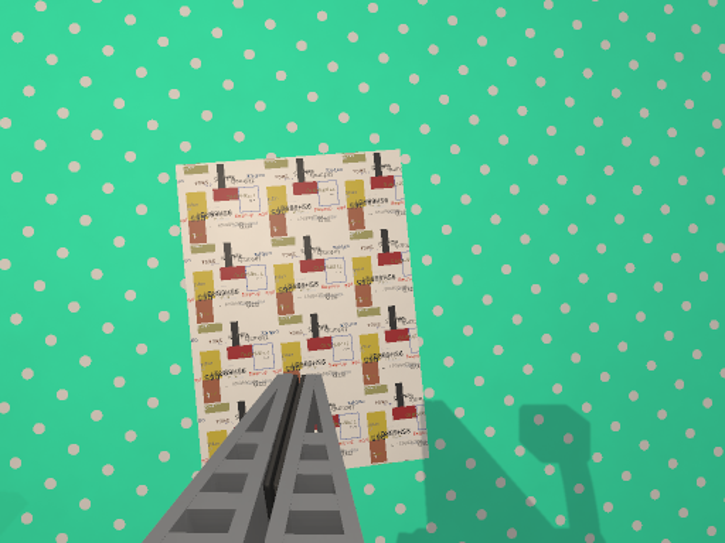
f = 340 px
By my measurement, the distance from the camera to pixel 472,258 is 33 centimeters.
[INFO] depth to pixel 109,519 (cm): 30.5
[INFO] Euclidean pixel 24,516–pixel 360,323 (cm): 34.5
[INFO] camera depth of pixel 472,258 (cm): 33
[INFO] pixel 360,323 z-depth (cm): 32.2
